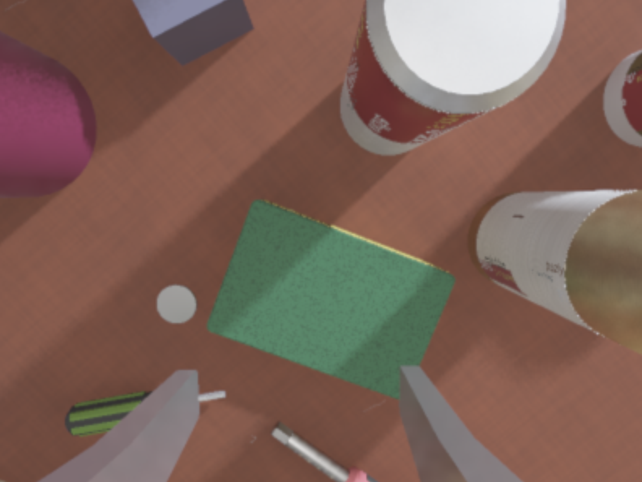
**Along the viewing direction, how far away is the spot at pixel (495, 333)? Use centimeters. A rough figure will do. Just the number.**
26

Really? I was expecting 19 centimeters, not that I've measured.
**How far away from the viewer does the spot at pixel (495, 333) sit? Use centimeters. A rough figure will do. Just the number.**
26

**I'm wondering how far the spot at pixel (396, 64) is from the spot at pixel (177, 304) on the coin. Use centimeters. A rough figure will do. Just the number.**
19

